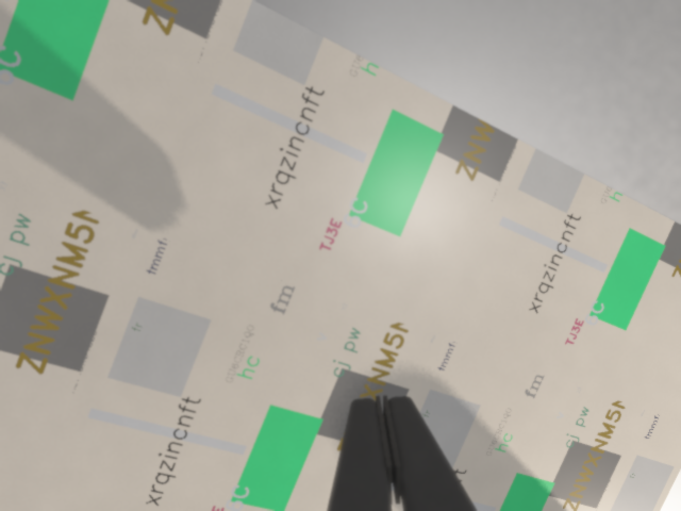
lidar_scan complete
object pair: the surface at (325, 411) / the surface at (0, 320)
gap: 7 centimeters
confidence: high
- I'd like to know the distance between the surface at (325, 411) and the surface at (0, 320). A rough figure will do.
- 7 centimeters
